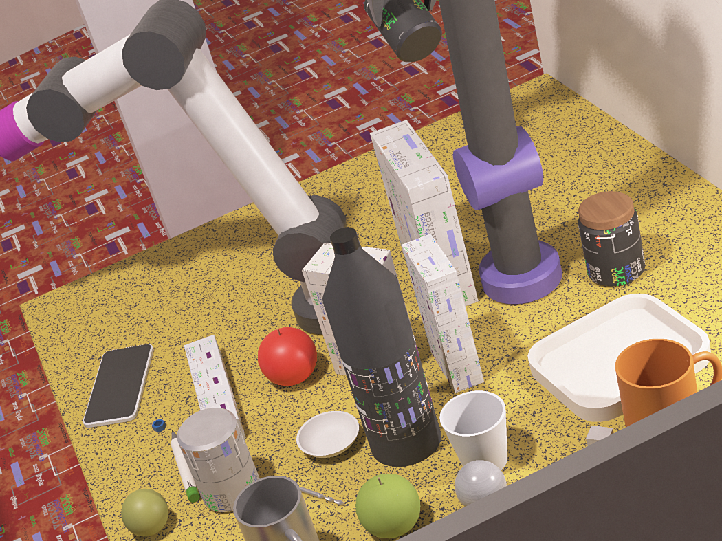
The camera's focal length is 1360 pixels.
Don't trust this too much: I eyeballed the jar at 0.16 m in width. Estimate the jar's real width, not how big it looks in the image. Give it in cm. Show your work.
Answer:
Depth ≈ 176.3 cm
Endpoints: (582, 243), (640, 234)
Span in the image = √((640 − 582)² + (243 − 234)²) = 59 px
Physical span = depth × span in the image ÷ focal length = 176.3 × 59 ÷ 1360 = 7.6 cm
